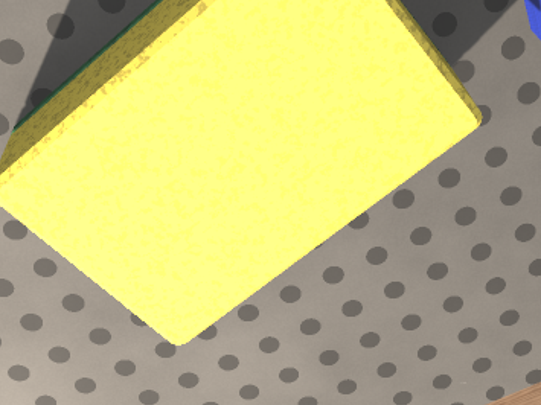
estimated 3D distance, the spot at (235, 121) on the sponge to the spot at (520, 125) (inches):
4
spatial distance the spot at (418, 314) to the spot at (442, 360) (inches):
1
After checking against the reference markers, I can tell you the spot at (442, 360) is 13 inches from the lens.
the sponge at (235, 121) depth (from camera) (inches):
9.1
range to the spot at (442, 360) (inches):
13
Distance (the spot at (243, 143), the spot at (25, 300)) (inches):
4.5
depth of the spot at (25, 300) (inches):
11.9
